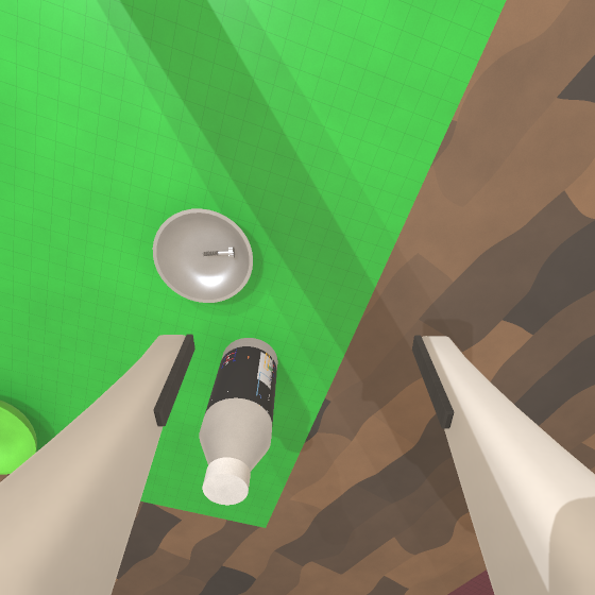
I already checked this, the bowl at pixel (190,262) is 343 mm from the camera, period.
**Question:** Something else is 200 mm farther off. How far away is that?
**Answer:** Going by the figure you gave, it's 543 mm.

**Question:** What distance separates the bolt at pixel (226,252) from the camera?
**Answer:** The camera is 331 mm from the bolt at pixel (226,252).

